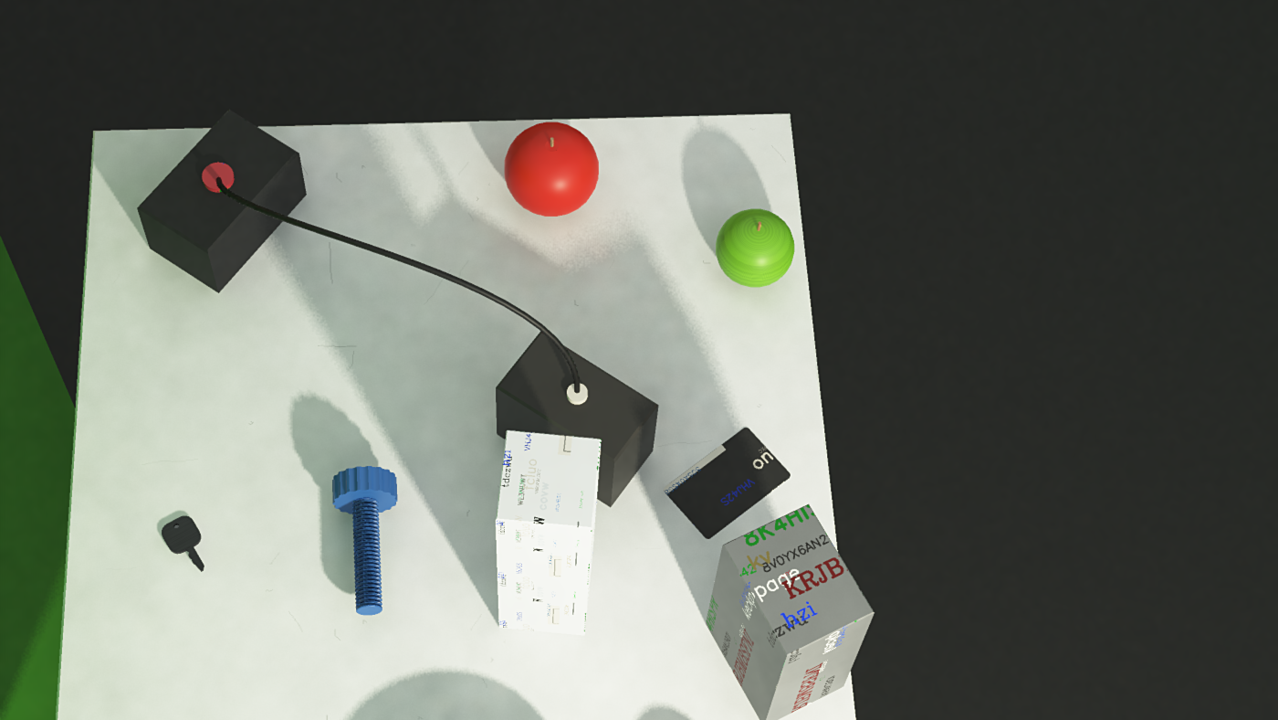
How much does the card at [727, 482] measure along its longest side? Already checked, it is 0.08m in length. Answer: 0.08m
